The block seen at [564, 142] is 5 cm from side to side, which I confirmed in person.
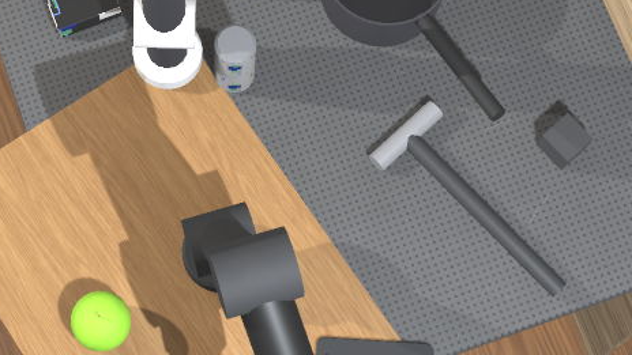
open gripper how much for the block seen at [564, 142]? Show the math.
Physical span ≈ 5.0 cm (given)
There's nothing to calculate: the width is 5.0 cm.
